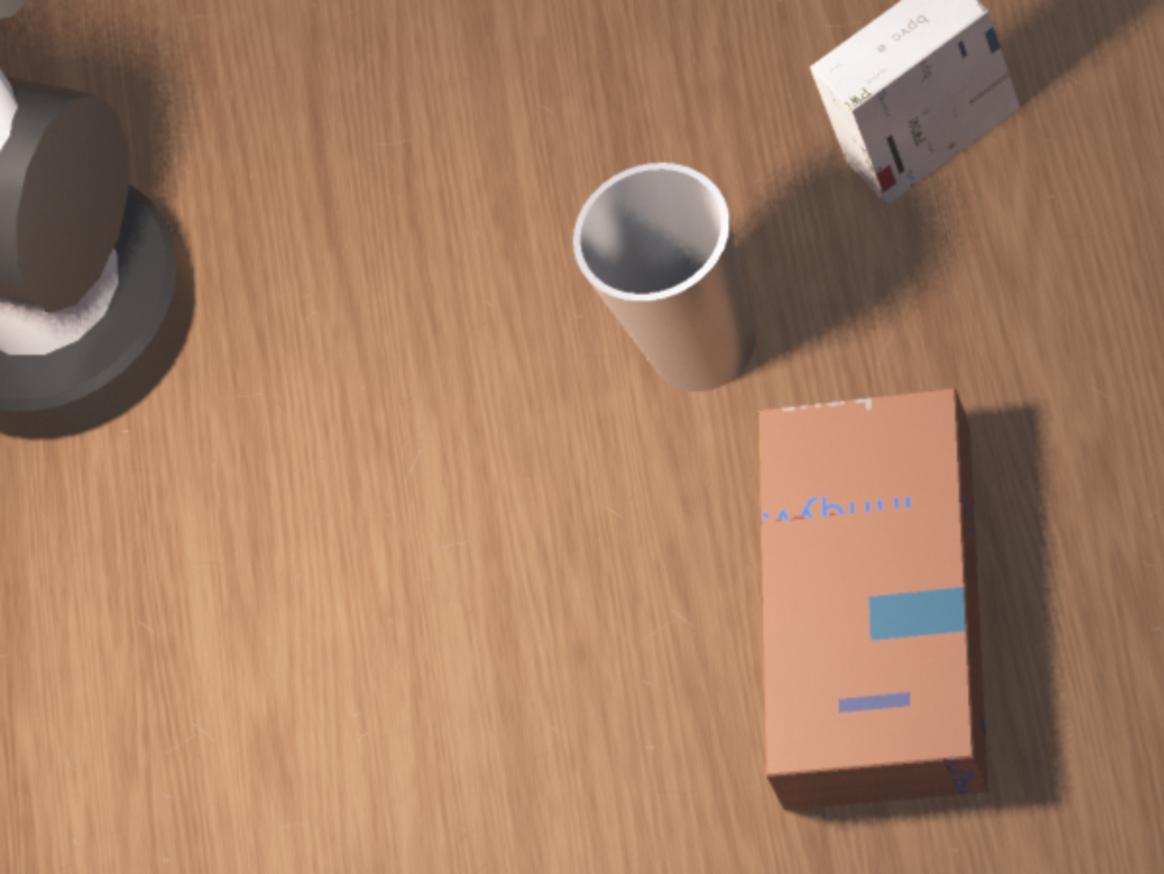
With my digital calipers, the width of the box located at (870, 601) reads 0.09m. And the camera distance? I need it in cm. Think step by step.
Actual span = 9.0 cm (as stated)
Edges: (764, 604), (976, 593)
Span in the image = sqrt((976 - 764)**2 + (604 - 593)**2) = 212 px
Focal length ~ 4550 px
Distance = focal length * actual span / span in the image = 4550 * 9.0 / 212 = 193.2 cm
